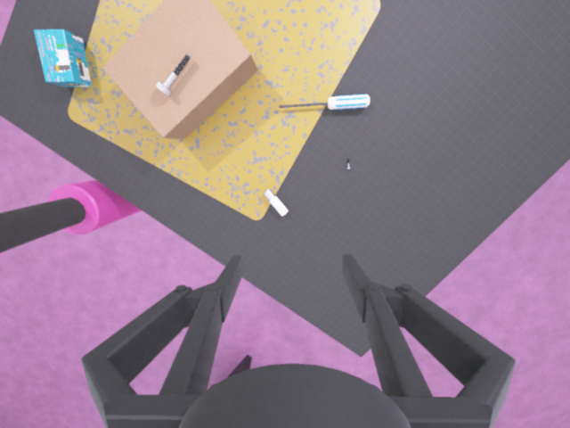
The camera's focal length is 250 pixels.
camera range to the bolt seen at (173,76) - 0.31 metres
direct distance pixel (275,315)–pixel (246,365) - 0.313 metres
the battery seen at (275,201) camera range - 0.414 metres
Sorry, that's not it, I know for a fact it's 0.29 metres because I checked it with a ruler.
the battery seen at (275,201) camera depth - 0.29 metres
